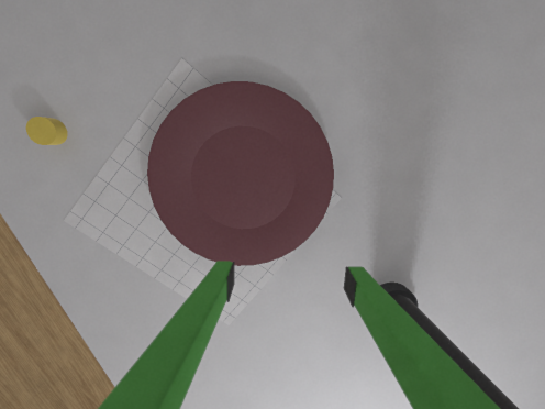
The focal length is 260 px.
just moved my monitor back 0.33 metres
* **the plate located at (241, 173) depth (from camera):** 0.383 metres
